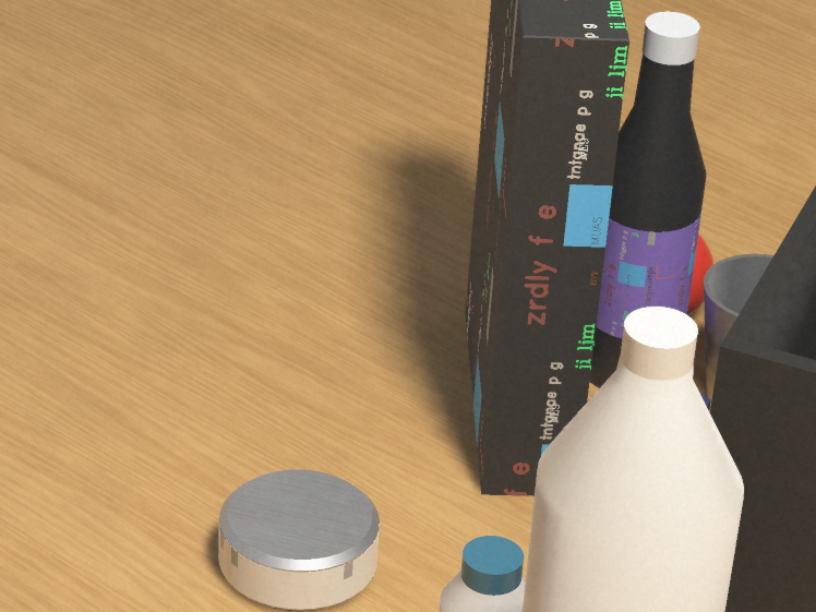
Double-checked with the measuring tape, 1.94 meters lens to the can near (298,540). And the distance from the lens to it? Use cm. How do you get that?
Depth = 194.0 cm (from the question)
Answer: 194.0 cm
